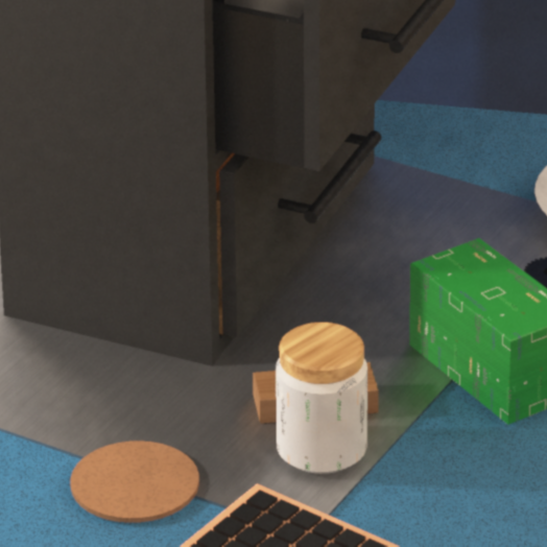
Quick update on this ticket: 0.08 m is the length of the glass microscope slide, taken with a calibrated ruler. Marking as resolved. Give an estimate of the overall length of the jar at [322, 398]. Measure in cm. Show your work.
Distance ~ 235.8 cm
Edges: (321, 323), (321, 473)
Span in pixels = 473 - 323 = 150 px
Focal length ~ 3290 px
Real span = distance * span in pixels / focal length = 235.8 * 150 / 3290 = 10.8 cm
